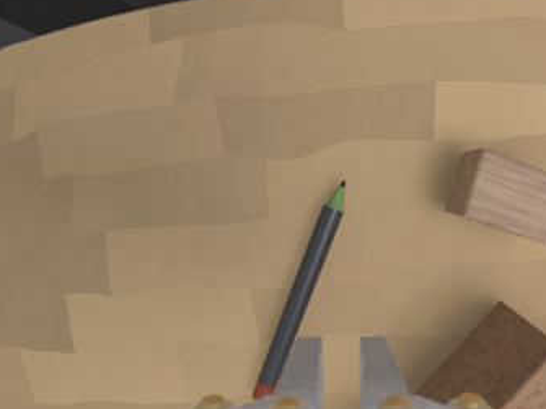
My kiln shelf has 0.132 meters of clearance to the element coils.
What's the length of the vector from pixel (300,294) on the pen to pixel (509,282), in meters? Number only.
0.107

